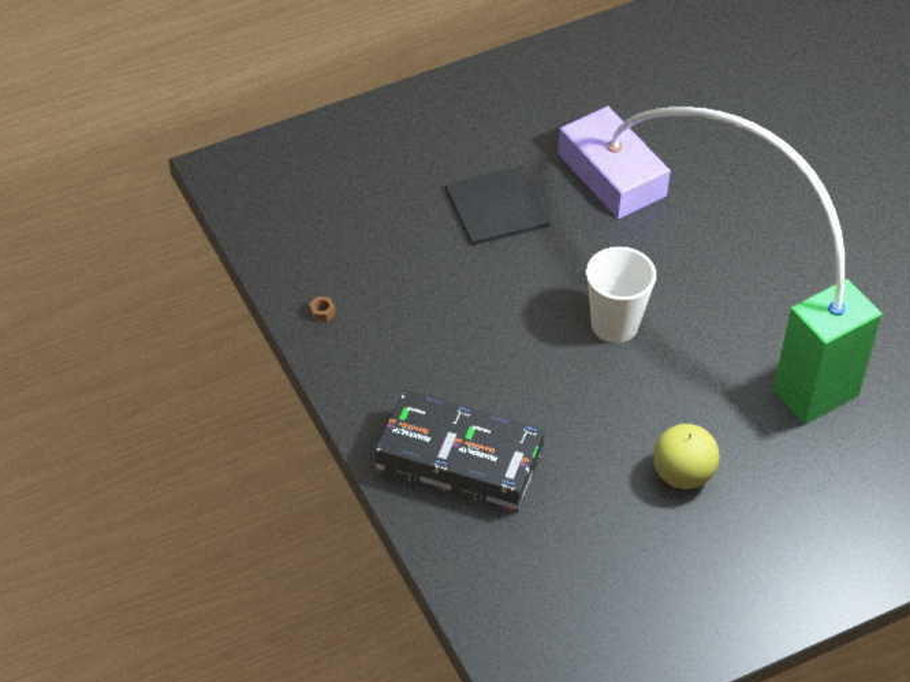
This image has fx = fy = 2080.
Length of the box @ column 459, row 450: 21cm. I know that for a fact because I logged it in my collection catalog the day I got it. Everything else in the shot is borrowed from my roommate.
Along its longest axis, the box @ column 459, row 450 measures 21cm.
